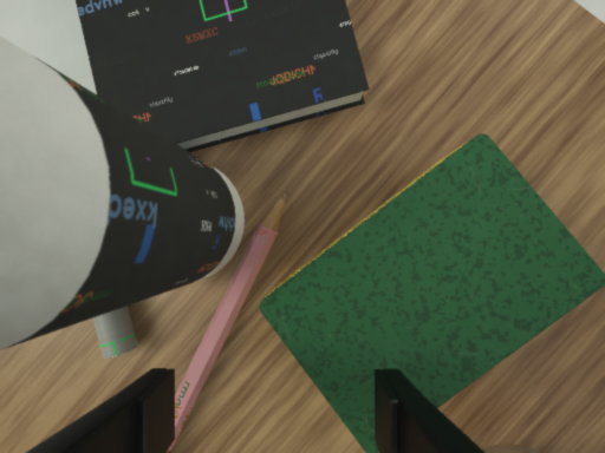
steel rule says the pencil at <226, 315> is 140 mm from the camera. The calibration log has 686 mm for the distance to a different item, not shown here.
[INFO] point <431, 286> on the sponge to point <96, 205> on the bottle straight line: 100 mm
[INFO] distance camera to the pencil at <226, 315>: 140 mm
